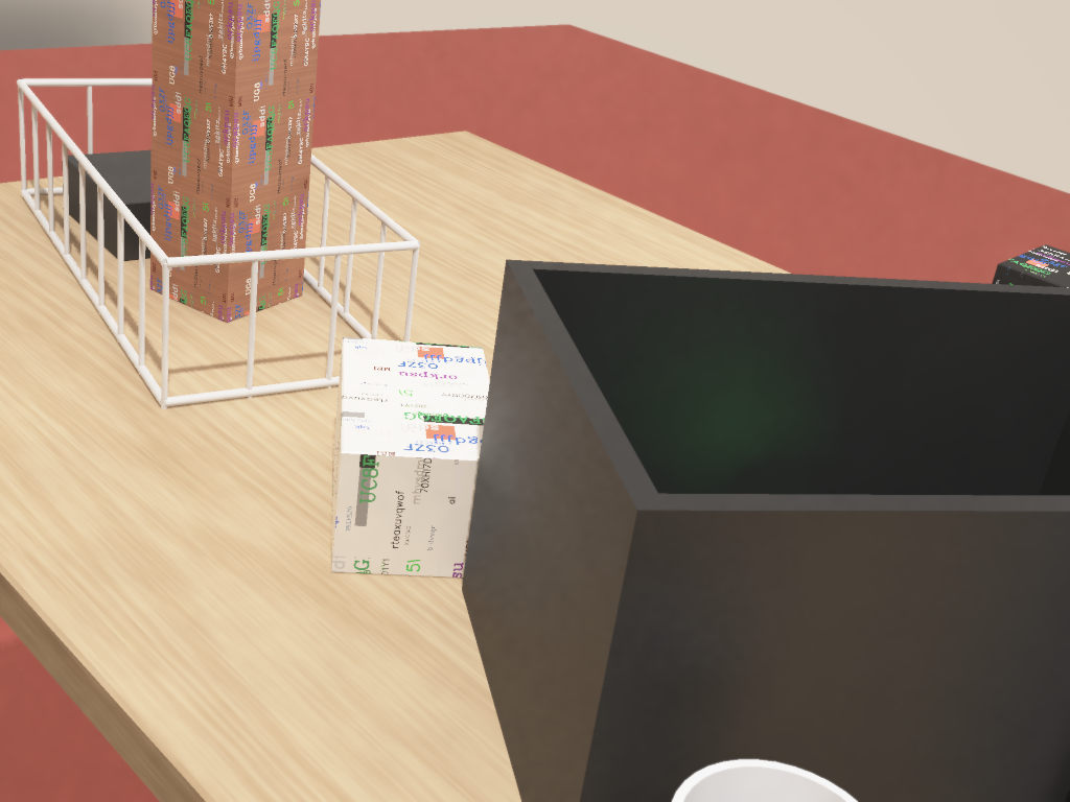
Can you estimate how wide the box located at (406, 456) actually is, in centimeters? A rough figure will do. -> 7 cm
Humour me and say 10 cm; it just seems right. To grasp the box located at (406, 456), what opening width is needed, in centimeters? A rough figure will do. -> 7 cm
